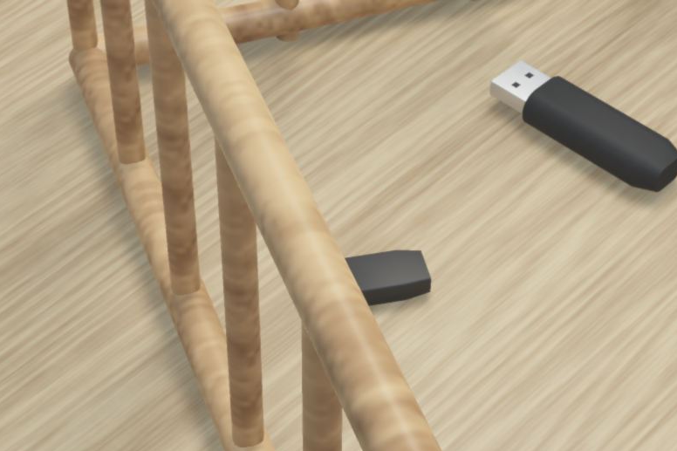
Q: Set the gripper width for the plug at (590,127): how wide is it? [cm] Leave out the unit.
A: 1.5
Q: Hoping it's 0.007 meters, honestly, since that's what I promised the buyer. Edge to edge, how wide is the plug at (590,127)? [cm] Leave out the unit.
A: 1.5
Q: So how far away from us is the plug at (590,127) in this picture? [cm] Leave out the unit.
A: 41.3
